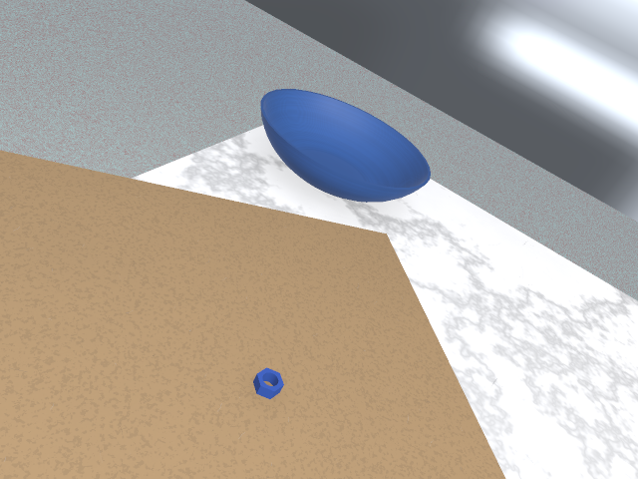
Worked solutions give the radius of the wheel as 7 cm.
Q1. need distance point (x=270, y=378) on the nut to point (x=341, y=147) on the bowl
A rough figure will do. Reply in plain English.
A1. Around 44 cm, point to point.

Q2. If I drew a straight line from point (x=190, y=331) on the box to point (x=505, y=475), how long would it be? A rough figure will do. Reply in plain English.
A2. Estimated: 23 cm.

